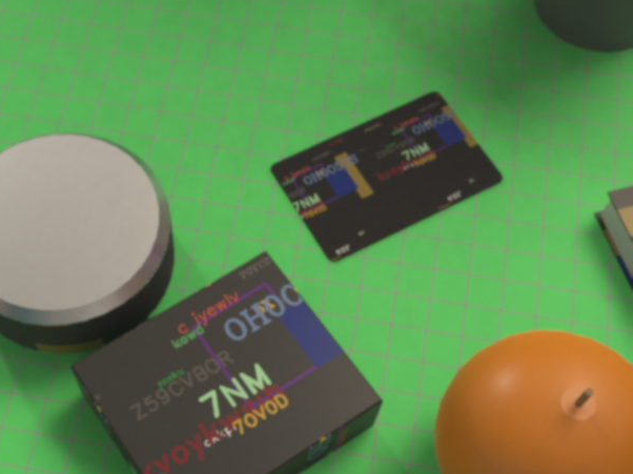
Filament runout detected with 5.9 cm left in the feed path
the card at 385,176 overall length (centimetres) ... 8.5
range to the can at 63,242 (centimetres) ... 36
